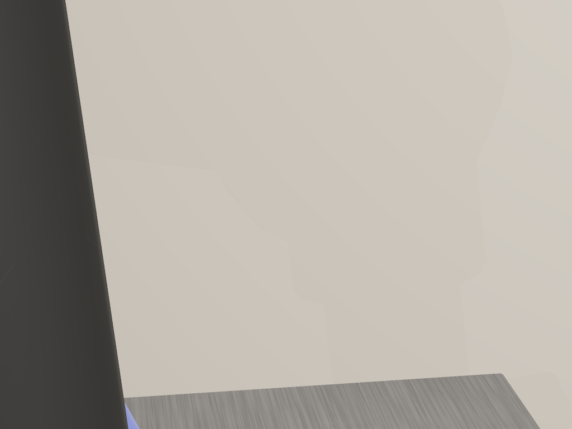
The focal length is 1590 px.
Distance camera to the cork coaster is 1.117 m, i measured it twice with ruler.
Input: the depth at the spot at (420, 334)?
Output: 2.737 m
